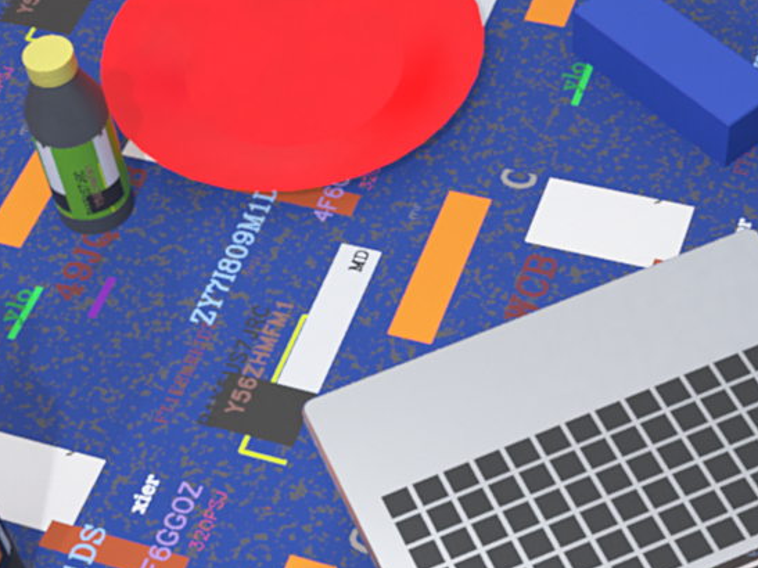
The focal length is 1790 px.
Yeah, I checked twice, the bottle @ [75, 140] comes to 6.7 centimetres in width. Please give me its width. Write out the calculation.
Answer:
True span = 6.7 cm (from the question)
So the width is 6.7 cm.
